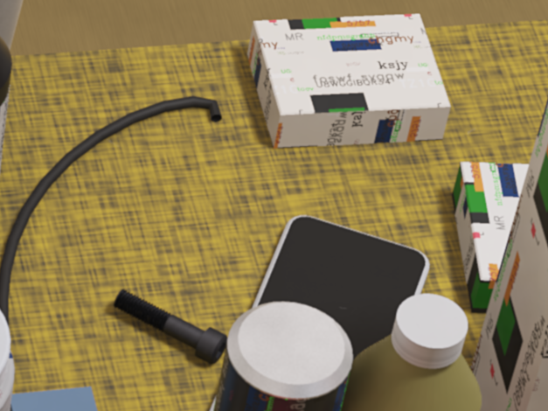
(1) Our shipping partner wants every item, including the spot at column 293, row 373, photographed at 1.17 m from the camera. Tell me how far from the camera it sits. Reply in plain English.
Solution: I'd say 1.36 m.
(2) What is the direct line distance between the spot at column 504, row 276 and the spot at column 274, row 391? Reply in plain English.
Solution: Close to 0.17 m.
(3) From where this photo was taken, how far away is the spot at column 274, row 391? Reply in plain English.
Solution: The depth is 1.35 m.
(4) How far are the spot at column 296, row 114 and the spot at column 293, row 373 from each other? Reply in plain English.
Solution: Around 0.29 m.
